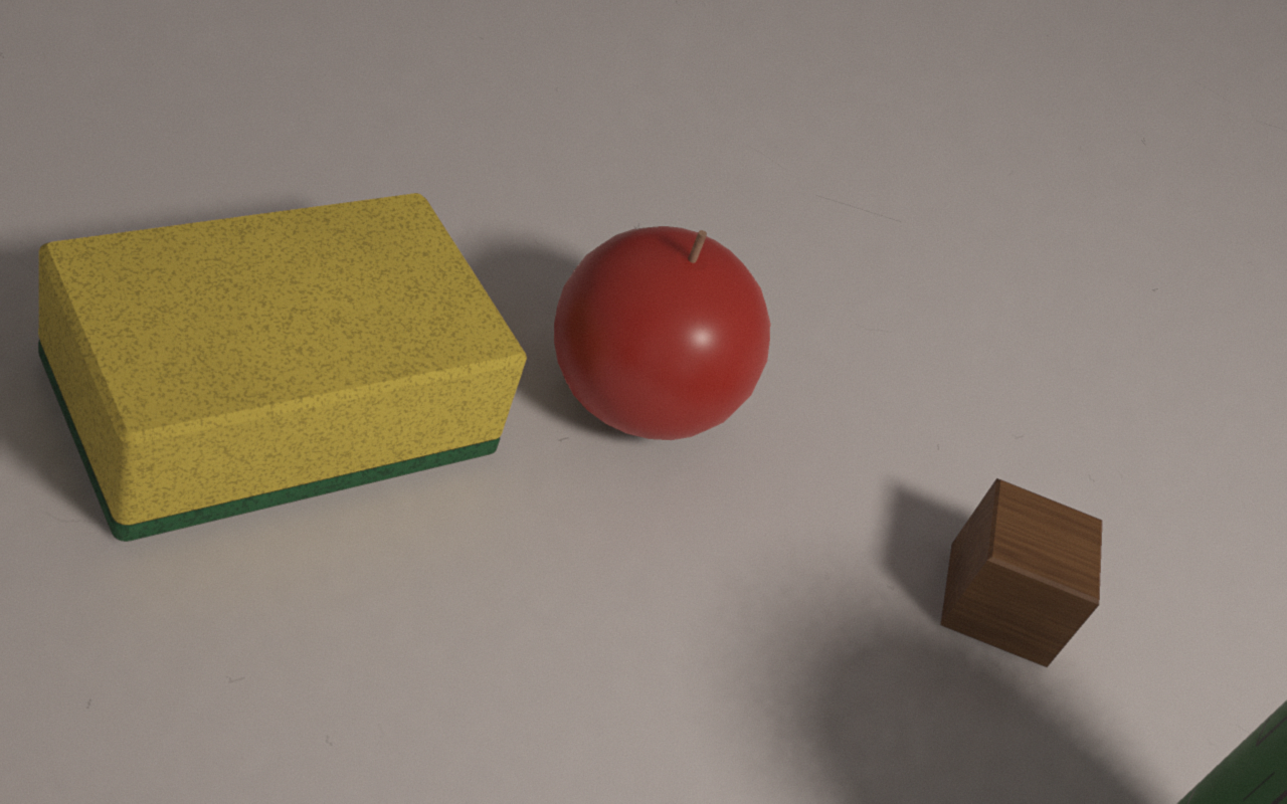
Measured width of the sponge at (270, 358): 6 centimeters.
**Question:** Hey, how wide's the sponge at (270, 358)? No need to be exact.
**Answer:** 6 centimeters

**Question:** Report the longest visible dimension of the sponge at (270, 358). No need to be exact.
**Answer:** 9 centimeters

